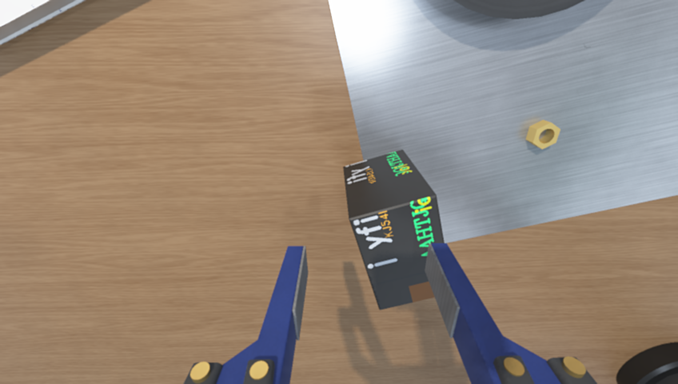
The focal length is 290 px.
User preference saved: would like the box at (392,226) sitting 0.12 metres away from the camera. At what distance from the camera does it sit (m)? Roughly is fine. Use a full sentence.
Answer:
The range from the camera to the box at (392,226) is 0.15 metres.
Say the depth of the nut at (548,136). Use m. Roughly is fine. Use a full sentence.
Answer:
Along the camera's viewing axis, the nut at (548,136) is 0.2 metres out.
